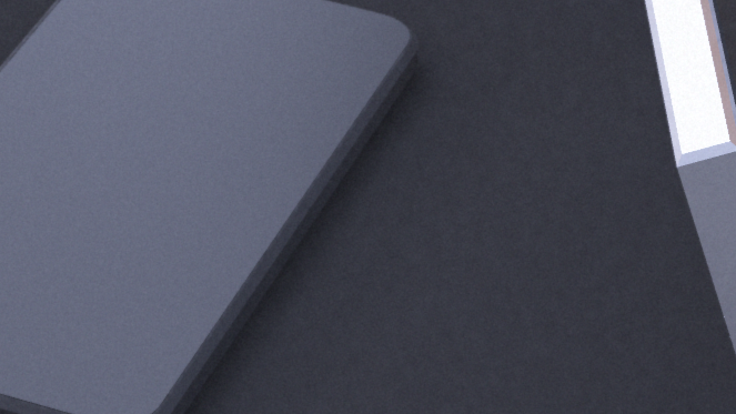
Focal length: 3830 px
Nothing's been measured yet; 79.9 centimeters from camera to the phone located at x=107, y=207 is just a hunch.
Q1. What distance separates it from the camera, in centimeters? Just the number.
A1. 75.8

